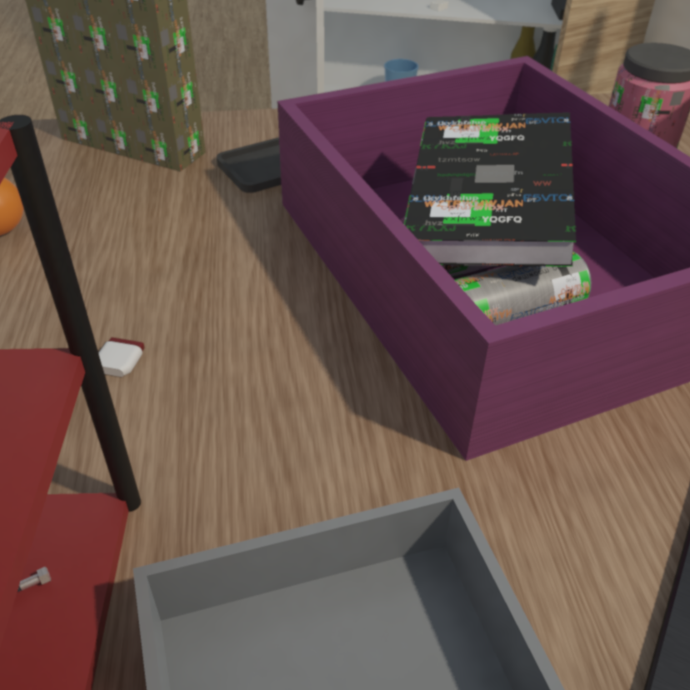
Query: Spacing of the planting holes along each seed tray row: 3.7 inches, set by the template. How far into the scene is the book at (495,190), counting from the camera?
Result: The book at (495,190) is at a depth of 25.9 inches.
